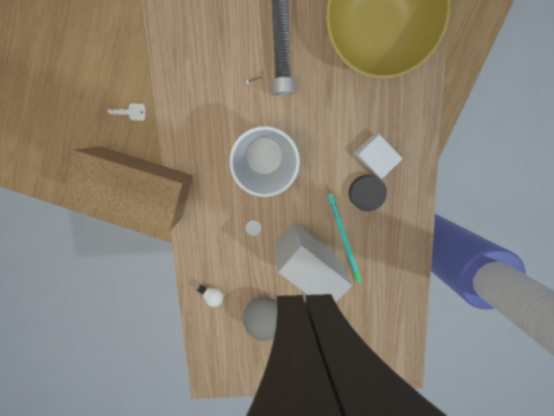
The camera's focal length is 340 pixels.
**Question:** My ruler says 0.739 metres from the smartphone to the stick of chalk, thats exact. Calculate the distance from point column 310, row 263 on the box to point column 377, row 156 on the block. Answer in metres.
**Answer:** 0.16

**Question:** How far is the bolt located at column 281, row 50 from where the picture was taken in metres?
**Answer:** 0.381

